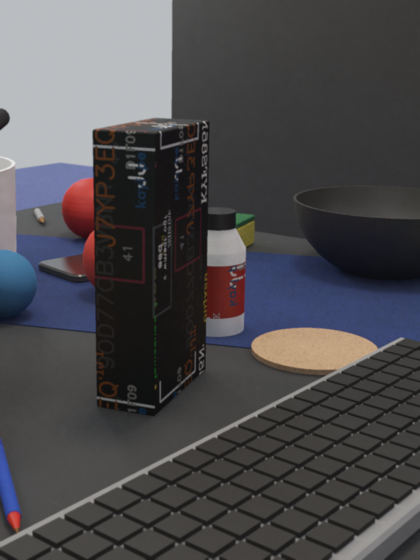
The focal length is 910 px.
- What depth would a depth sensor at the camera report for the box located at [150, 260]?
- 550mm
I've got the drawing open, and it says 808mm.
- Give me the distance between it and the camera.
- 808mm
